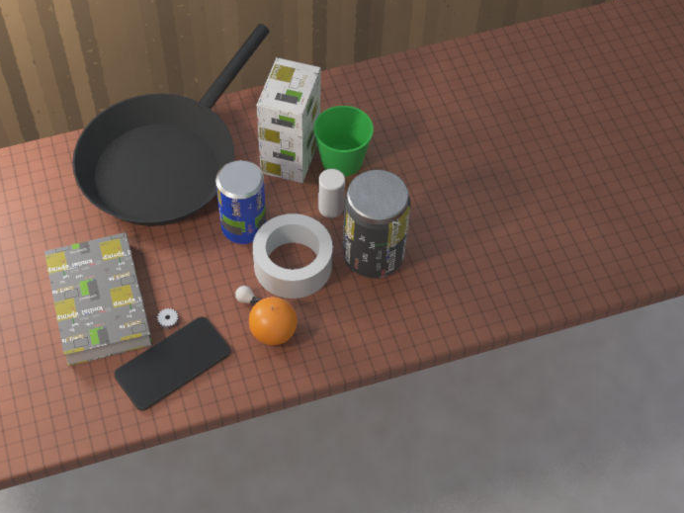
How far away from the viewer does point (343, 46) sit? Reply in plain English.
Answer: The distance from the camera to point (343, 46) is 2.3 m.
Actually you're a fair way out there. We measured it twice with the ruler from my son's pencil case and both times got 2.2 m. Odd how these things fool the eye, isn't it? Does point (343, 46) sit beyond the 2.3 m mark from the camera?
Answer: No.
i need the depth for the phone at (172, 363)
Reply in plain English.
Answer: The camera depth at the phone at (172, 363) is 1.5 m.
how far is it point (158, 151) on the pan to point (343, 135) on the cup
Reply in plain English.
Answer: Straight-line distance, point (158, 151) on the pan to point (343, 135) on the cup: 0.3 m.
